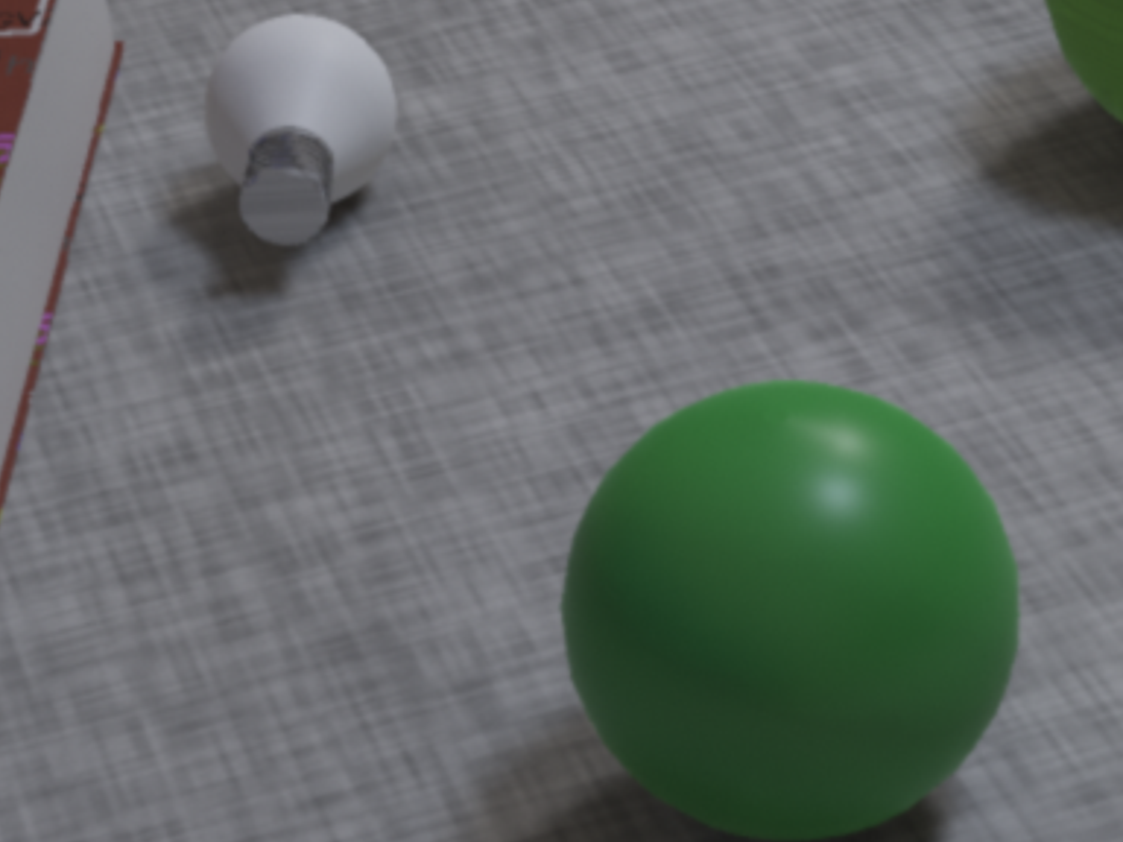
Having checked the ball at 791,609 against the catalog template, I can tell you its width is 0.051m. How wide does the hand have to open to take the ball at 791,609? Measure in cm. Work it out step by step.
Real size = 5.1 cm (from the question)
There's nothing to calculate: the width is 5.1 cm.
